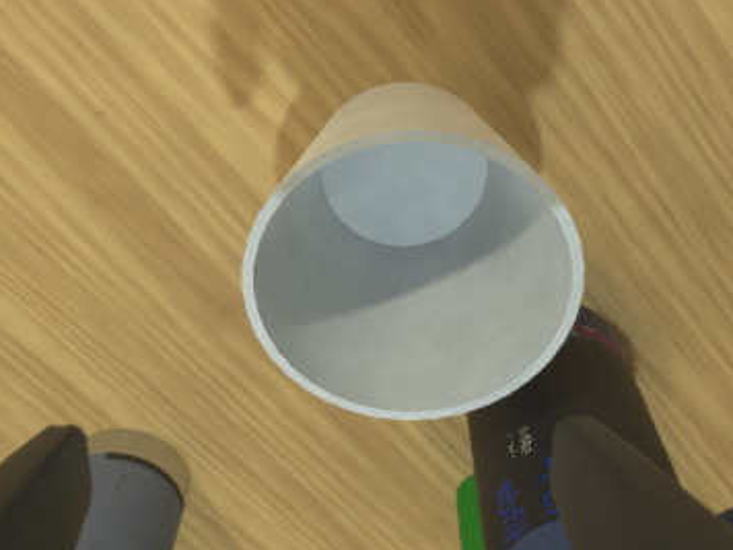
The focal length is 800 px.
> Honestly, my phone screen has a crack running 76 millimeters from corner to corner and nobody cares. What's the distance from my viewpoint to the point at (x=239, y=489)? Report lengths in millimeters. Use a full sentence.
Measured from the camera, the point at (x=239, y=489) is 360 millimeters away.
